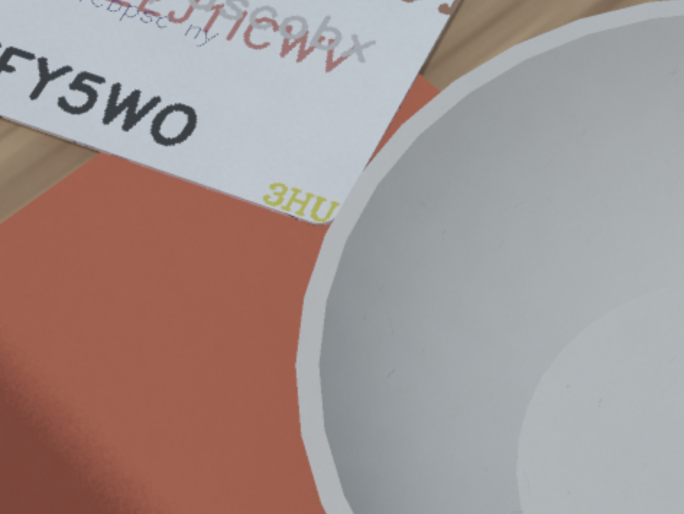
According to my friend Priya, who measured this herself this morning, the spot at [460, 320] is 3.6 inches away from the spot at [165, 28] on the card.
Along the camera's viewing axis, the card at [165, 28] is 16.9 inches out.
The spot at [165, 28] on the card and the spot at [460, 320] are 3.6 inches apart.
